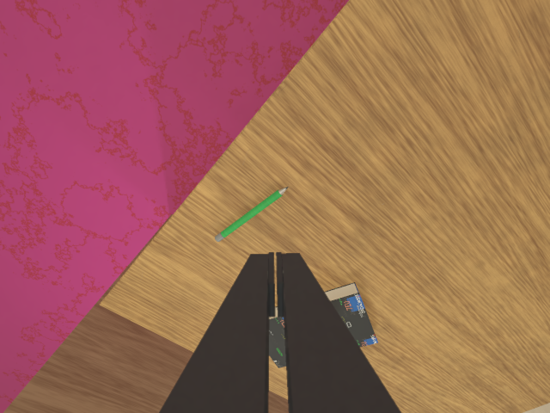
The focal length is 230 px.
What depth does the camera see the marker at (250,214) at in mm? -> ~363mm.
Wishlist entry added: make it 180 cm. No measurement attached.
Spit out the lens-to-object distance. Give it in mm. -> ~363mm.
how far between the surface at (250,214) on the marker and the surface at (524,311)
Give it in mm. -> ~586mm.
